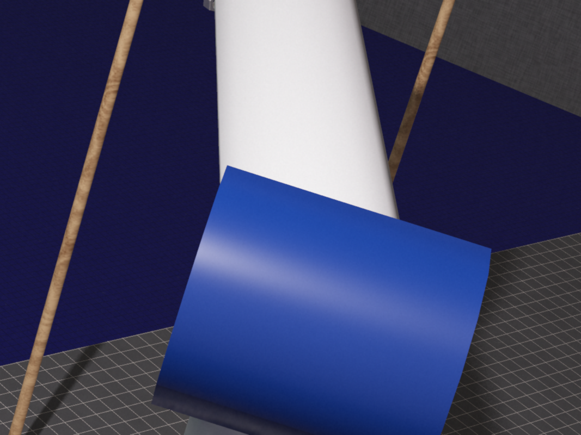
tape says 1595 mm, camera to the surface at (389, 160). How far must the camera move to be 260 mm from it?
1335 mm
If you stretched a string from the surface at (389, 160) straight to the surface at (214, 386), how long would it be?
889 mm
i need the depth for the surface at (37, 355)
1455 mm
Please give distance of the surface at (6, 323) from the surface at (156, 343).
1319 mm
